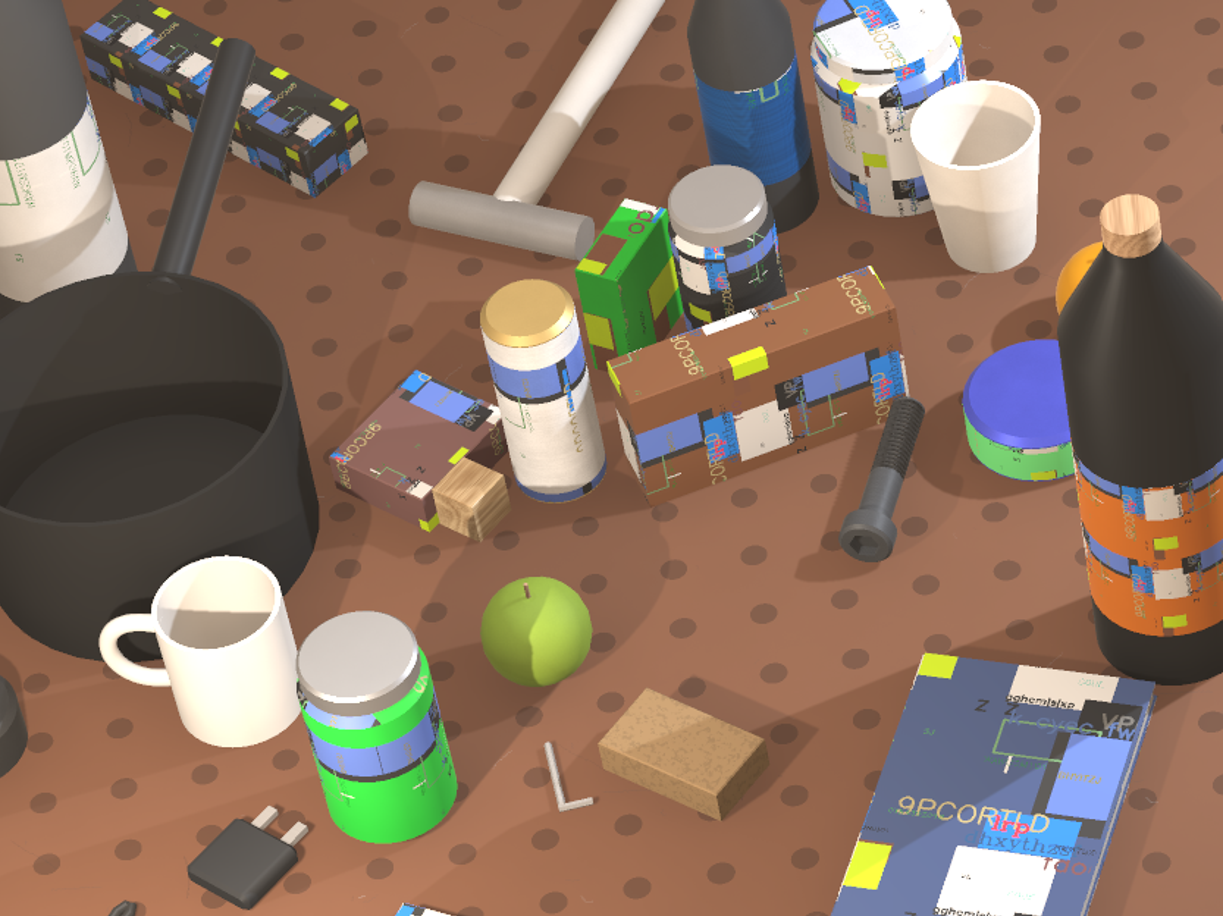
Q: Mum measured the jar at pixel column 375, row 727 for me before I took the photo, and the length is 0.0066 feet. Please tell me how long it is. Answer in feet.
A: I think there's been a mix-up: it looks like 0.4 feet, not 0.0066 feet.
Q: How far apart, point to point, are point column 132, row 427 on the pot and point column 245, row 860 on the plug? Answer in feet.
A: Around 1.2 feet.
